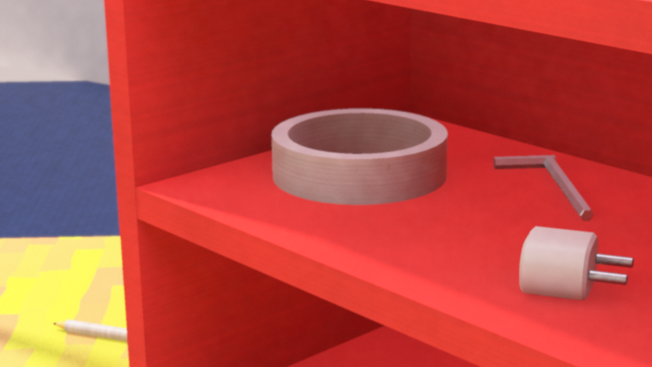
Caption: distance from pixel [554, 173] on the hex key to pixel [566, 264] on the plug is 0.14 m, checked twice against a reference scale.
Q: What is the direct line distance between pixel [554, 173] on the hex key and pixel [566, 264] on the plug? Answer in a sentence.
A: No need to estimate: it's 0.14 m.
